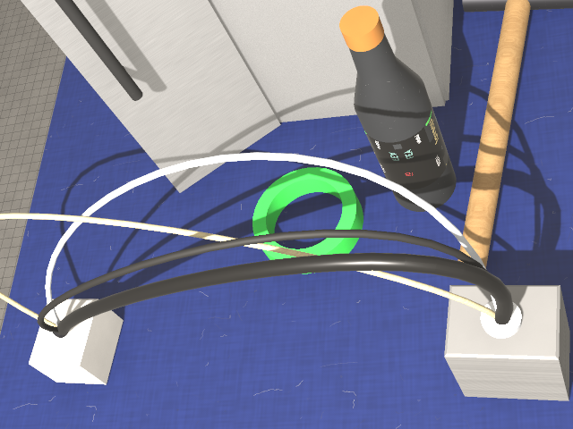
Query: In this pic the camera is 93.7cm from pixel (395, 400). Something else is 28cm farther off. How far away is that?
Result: 121.7cm.
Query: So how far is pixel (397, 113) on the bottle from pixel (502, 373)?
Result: 26.5cm.
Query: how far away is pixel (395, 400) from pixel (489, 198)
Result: 23.9cm.
